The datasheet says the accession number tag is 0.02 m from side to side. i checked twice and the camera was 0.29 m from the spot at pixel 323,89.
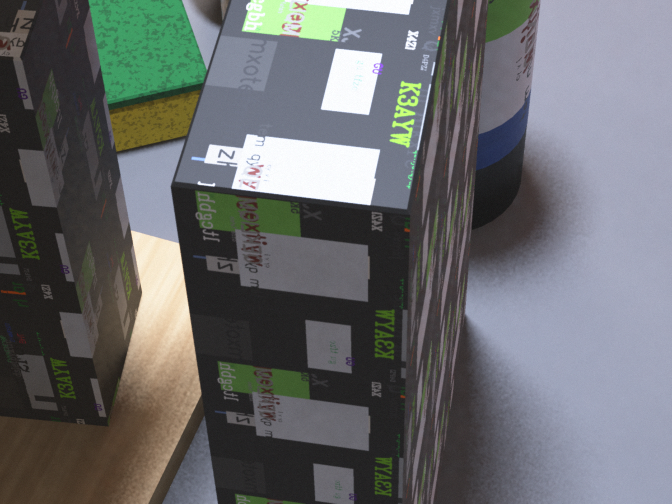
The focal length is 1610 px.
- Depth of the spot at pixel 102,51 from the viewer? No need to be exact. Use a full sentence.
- The camera is separated from the spot at pixel 102,51 by 0.61 m.
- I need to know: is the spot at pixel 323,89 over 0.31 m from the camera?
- no
